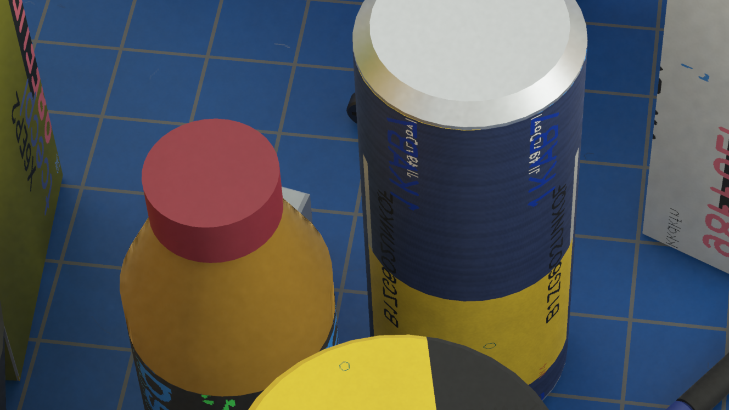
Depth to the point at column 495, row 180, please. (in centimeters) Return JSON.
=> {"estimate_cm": 50.6}
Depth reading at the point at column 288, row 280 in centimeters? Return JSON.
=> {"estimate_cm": 50.1}
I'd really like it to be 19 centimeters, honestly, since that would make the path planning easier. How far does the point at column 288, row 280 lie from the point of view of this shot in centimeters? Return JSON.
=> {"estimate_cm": 50.1}
